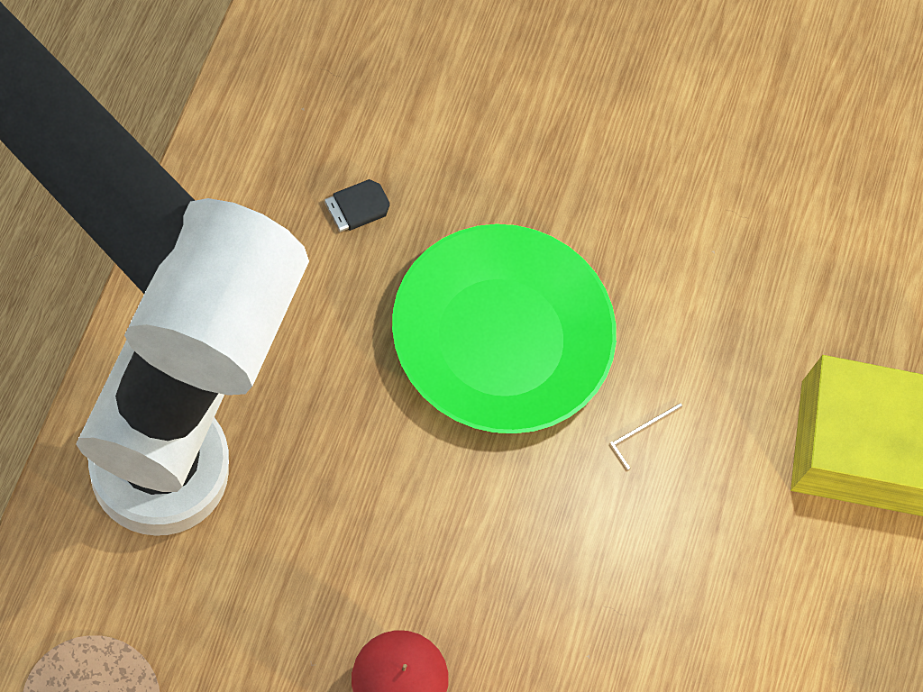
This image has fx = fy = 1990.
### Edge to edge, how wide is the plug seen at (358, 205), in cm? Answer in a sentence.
My estimate is 3 centimeters.

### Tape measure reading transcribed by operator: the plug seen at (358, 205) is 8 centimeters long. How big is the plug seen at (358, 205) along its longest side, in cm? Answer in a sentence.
It's 8 centimeters long.

